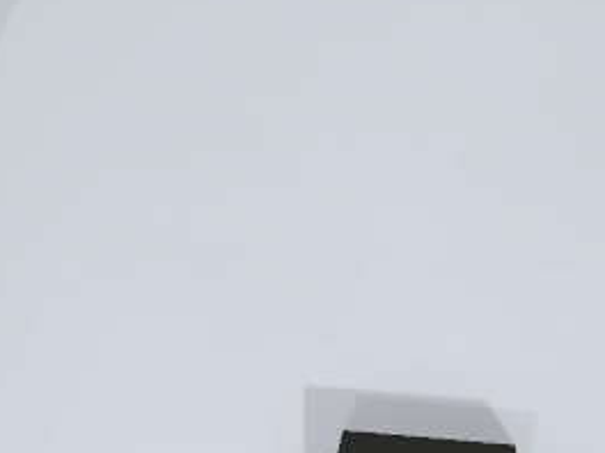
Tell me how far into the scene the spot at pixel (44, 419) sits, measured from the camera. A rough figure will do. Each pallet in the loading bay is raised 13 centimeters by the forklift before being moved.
Depth: 35 centimeters.

